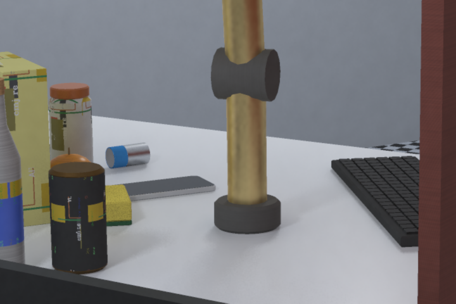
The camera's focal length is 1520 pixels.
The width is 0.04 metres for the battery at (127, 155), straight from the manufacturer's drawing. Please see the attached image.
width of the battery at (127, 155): 0.04 metres.
